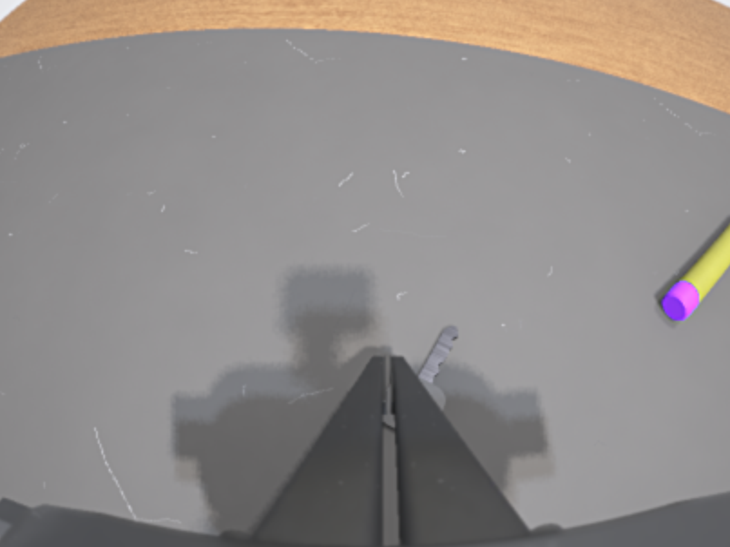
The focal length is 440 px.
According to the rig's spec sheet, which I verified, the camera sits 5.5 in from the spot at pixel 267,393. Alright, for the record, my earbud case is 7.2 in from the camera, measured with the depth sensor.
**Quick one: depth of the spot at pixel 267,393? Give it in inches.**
5.5

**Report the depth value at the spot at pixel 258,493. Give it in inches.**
4.8

